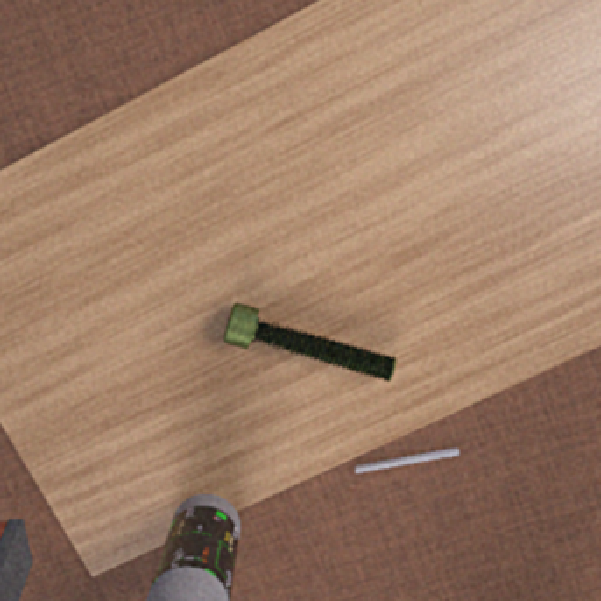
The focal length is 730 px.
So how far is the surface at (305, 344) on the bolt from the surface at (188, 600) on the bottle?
14.7 cm
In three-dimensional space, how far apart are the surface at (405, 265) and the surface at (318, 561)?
19.8 cm
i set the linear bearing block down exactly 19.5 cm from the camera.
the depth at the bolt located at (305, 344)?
42 cm
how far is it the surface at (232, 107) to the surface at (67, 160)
10 cm
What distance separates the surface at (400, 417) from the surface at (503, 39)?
22.6 cm
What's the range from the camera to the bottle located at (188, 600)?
35.9 cm
